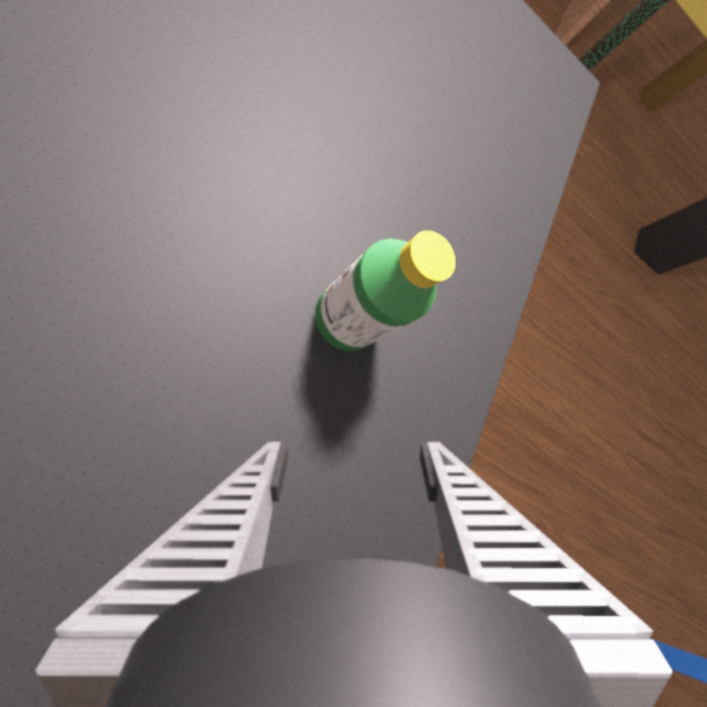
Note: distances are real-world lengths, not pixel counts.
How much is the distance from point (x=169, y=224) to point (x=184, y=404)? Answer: 0.131 m
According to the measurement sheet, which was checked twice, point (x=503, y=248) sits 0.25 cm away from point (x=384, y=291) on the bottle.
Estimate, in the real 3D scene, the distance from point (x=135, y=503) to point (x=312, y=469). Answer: 0.116 m
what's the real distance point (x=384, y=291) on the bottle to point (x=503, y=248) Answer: About 0.25 m, going by the photo. Is 0.25 cm a typo?
